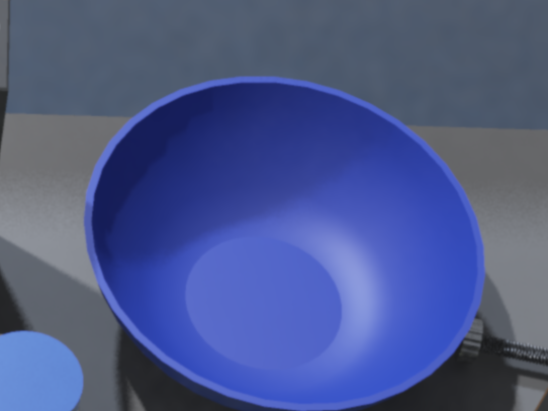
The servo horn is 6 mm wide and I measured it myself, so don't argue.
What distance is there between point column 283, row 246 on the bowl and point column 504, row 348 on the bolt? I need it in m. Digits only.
0.104
